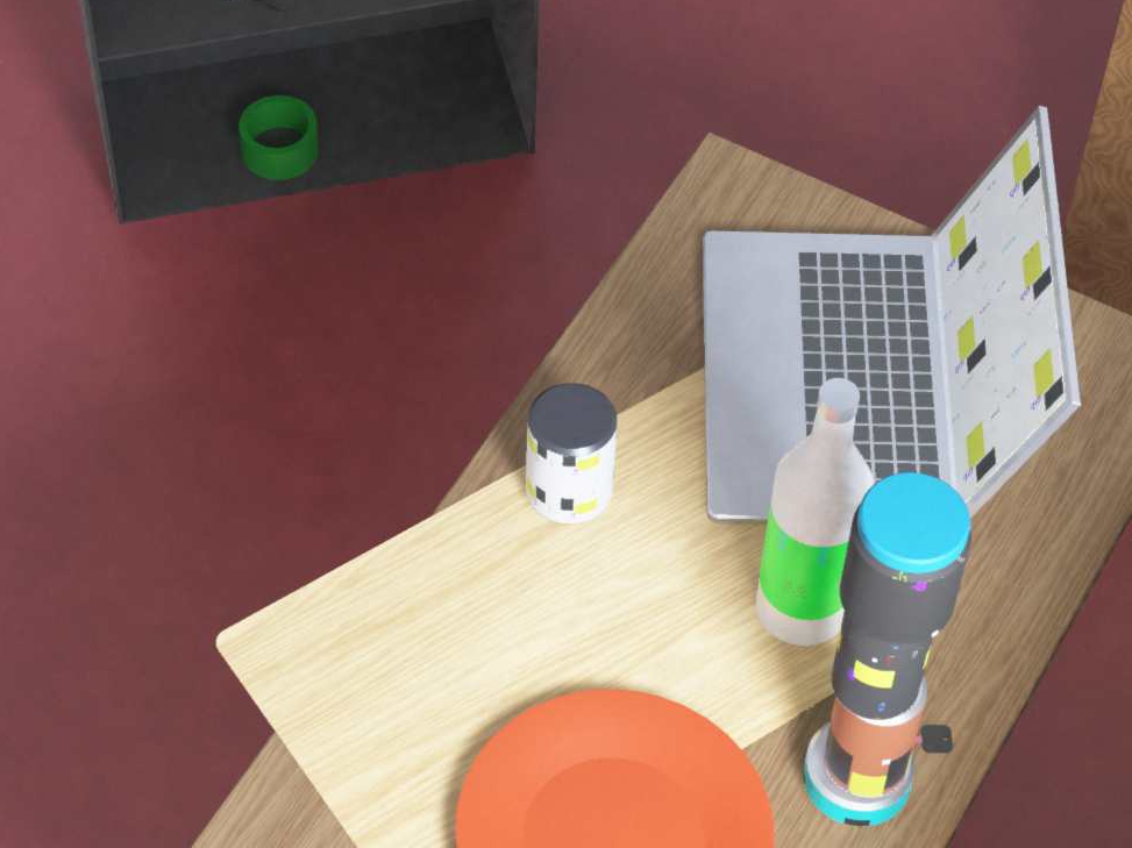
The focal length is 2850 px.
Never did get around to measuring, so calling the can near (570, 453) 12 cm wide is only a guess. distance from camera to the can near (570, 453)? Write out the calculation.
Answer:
Actual span ~ 7.2 cm
Opposite edges: (527, 450), (614, 456)
Apparent span = sqrt((614 - 527)**2 + (456 - 450)**2) = 87 px
Distance from the camera = focal length * actual span / apparent span = 2850 * 7.2 / 87 = 235.9 cm
